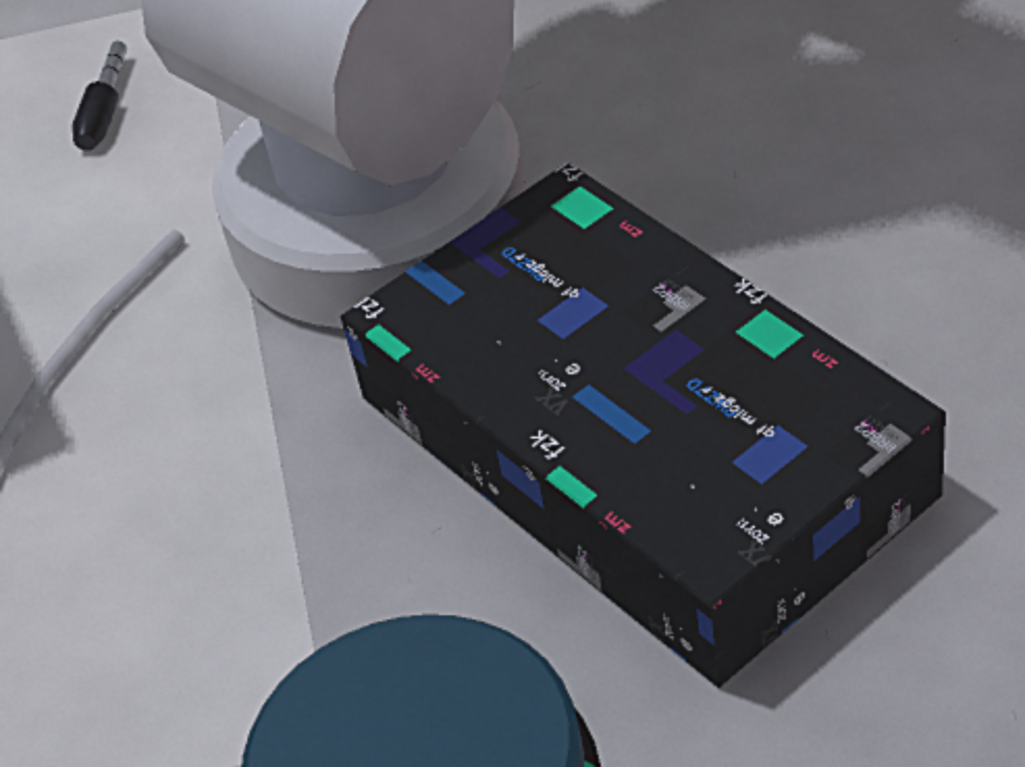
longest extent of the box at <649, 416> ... 17.2 cm
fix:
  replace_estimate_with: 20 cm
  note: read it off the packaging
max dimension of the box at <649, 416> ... 20 cm
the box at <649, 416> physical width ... 12.2 cm
